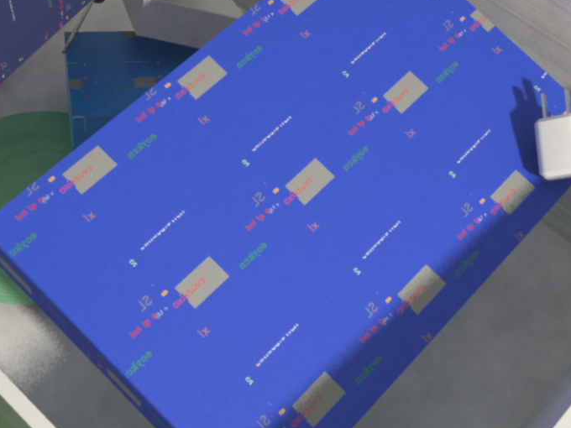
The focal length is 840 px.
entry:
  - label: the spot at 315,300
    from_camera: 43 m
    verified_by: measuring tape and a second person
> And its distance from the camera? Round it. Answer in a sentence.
It looks closer to 43 centimetres, so I'd double-check that 43 m.
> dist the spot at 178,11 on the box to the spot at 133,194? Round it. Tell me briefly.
Straight line: 21 centimetres.
